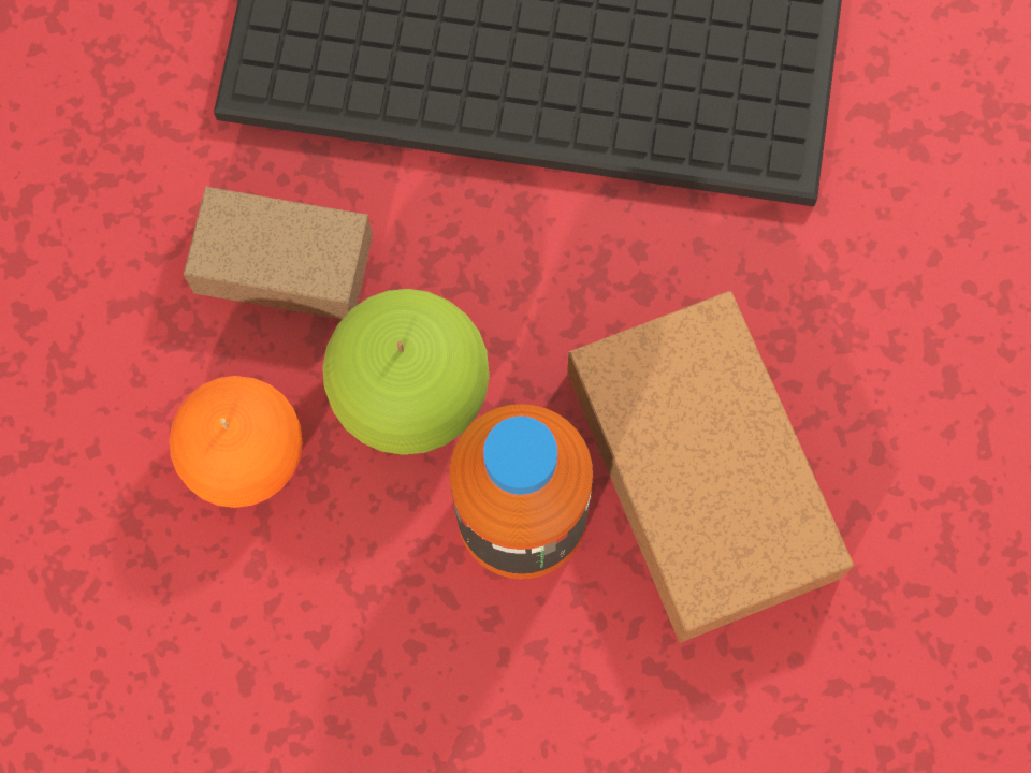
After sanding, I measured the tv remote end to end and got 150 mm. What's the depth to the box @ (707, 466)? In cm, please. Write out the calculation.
Physical size: about 14.2 cm
Opposite edges: (648, 321), (768, 607)
Size in the image = sqrt((768 - 648)^2 + (607 - 321)^2) = 310 px
Focal length: about 1840 px
Distance from the camera = focal length * physical size / size in the image = 1840 * 14.2 / 310 = 84.3 cm
